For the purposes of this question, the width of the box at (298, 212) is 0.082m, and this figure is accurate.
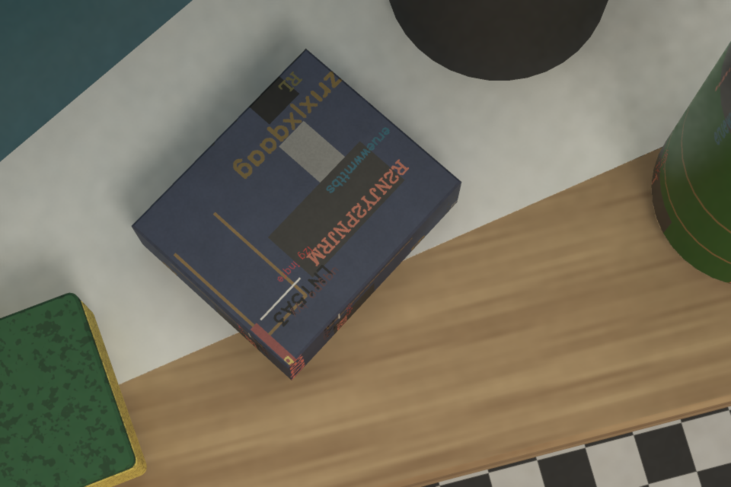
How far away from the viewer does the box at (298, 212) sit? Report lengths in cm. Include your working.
Real size ≈ 8.2 cm, as given
Opposite edges: (209, 305), (384, 116)
Size in the image = sqrt((384 - 209)^2 + (305 - 116)^2) = 258 px
Focal length ≈ 1410 px
Depth = focal length * real size / size in the image = 1410 * 8.2 / 258 = 44.8 cm
